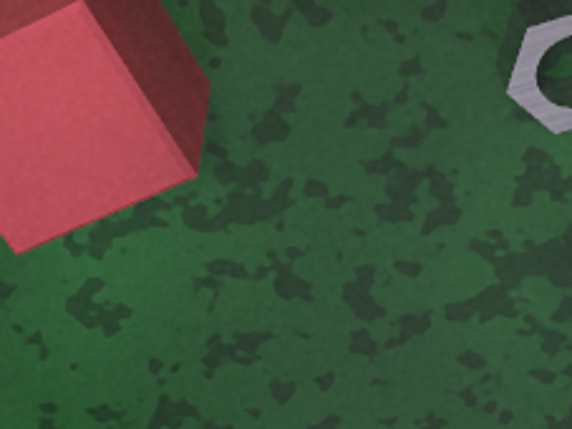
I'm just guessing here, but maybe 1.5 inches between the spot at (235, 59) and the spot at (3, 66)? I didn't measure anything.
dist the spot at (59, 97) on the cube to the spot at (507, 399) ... 4.5 inches.
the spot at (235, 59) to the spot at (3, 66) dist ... 1.7 inches.
